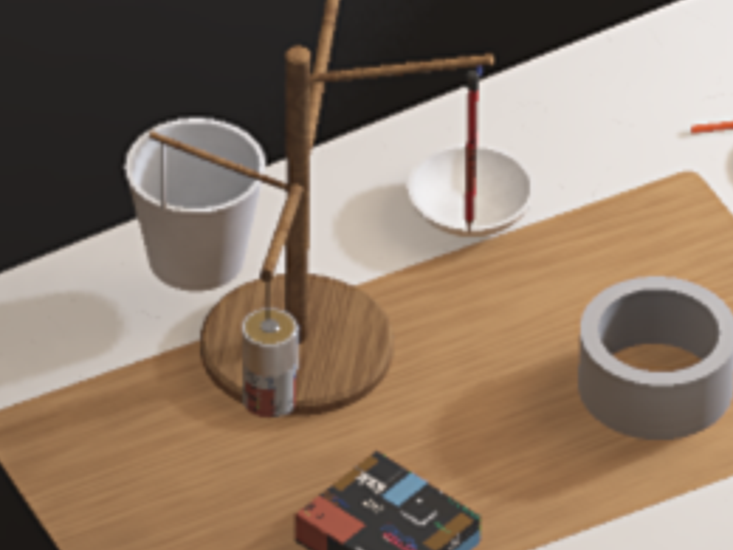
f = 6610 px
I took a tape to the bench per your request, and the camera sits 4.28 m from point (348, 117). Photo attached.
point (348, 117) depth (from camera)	4.28 m
